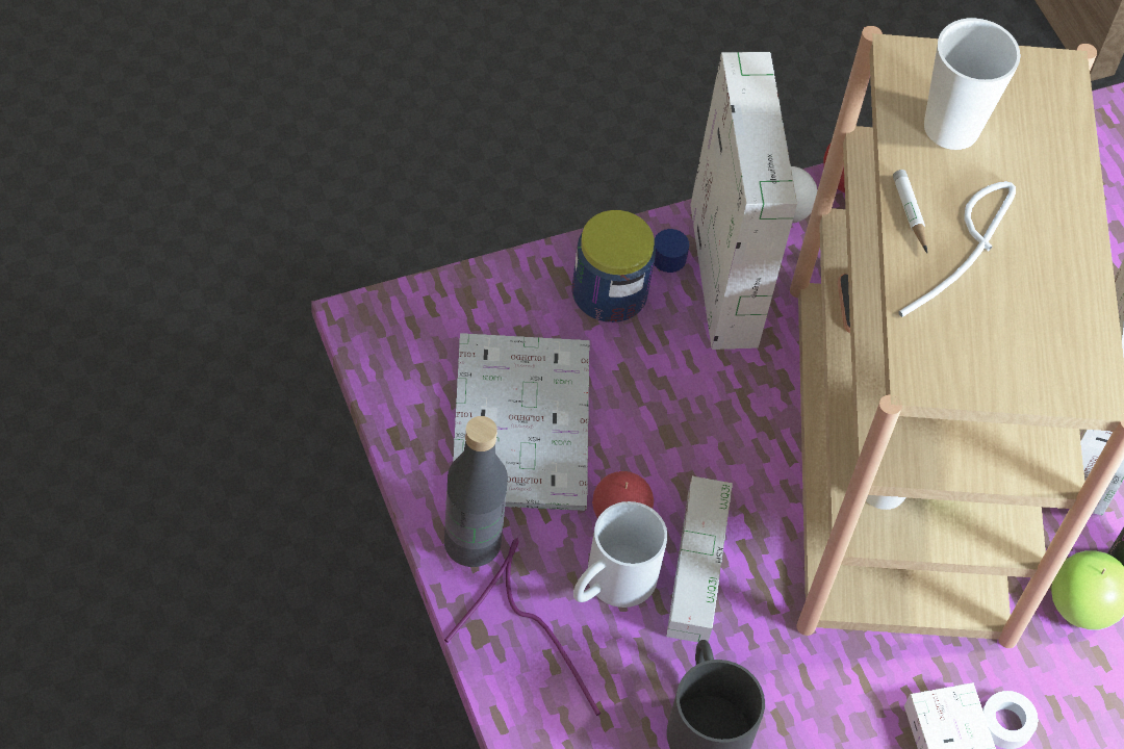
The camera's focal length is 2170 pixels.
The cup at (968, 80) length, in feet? ~0.4 ft
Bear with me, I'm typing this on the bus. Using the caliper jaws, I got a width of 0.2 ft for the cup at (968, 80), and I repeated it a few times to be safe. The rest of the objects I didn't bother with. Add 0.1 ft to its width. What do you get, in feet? 0.3 ft
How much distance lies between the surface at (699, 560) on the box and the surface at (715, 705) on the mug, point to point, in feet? ~0.5 ft
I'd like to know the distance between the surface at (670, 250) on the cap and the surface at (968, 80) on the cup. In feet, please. ~1.8 ft
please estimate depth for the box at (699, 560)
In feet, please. ~6.7 ft
